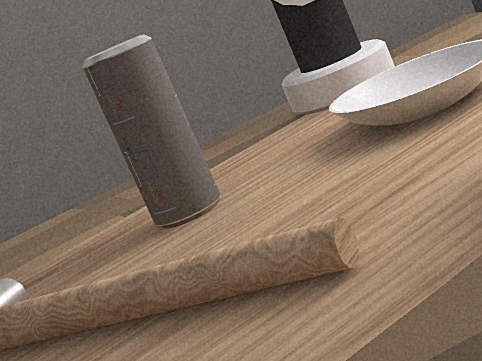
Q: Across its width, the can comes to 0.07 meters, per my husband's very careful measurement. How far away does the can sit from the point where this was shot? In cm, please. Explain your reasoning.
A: True span ≈ 7.0 cm (from the question)
Edge pixels: (120, 147), (186, 118)
Apparent span = √((186 − 120)² + (147 − 118)²) = 72 px
Focal length ≈ 950 px
Depth = focal length × true span / apparent span = 950 × 7.0 / 72 = 92.4 cm
